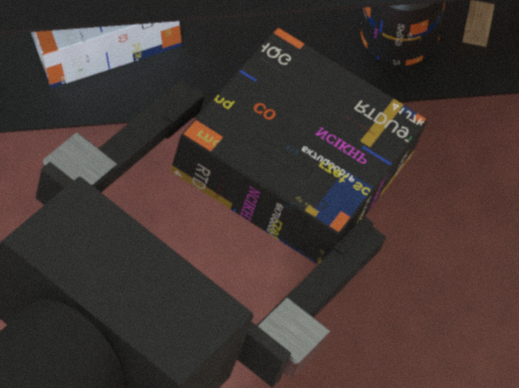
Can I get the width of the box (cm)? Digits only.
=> 8.2
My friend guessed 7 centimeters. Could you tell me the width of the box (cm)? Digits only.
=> 8.2
